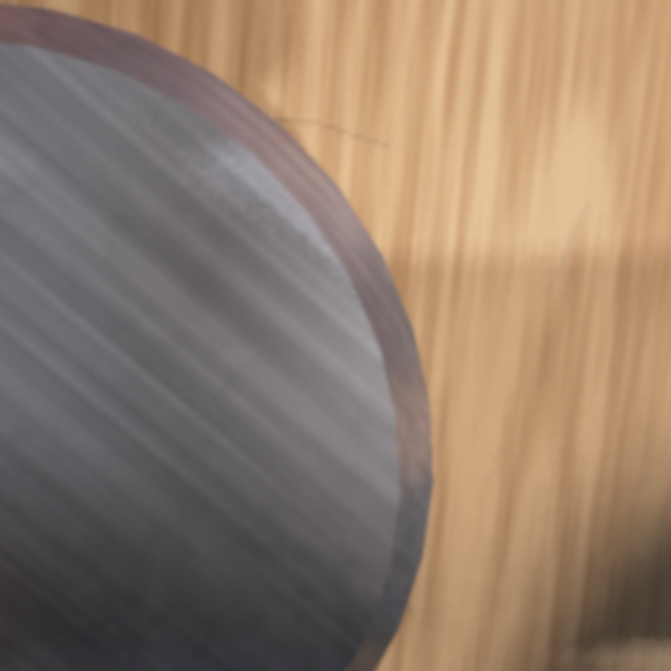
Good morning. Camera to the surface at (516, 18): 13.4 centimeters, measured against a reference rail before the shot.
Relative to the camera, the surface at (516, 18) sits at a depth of 13.4 centimeters.
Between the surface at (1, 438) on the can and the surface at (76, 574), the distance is 1.7 centimeters.
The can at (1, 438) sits 9 centimeters from the camera.
